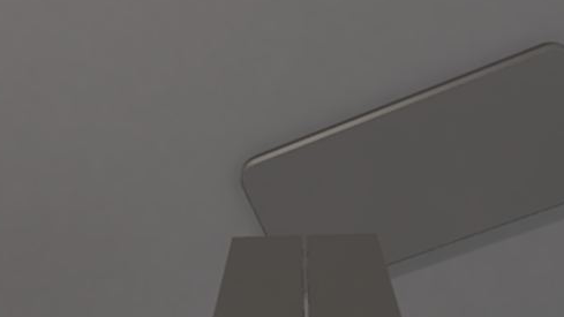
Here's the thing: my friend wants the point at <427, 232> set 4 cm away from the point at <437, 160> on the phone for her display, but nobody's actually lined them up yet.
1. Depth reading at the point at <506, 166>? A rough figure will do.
21 cm.
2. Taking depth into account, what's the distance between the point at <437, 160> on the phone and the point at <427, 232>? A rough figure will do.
3 cm.
